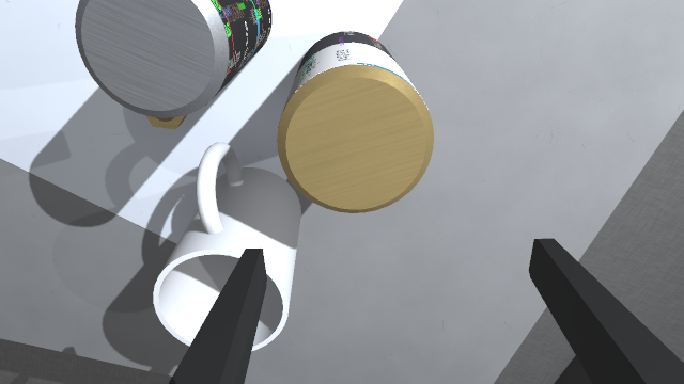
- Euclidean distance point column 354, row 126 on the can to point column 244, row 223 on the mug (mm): 102
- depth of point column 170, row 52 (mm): 155
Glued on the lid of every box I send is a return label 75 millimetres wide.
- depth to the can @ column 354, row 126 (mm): 181
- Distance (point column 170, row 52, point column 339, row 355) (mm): 320
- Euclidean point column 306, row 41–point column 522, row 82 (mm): 145
